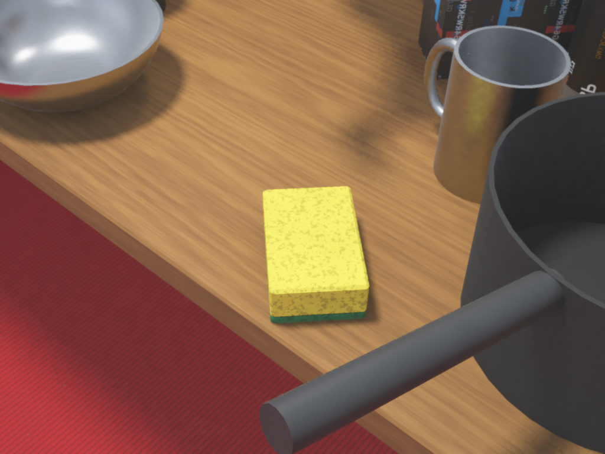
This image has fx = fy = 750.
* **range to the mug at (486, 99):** 51 cm
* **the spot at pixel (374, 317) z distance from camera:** 49 cm
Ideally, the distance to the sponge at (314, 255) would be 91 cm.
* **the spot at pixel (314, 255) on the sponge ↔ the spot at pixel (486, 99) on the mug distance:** 16 cm
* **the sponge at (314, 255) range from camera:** 49 cm
